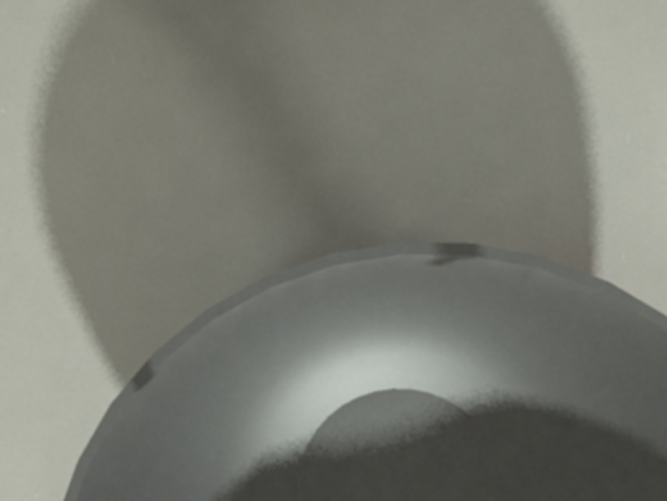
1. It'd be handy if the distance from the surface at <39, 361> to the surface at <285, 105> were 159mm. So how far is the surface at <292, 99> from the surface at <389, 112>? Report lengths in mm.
They're about 38mm apart.
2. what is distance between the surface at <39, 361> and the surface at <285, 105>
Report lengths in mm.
About 141mm apart.
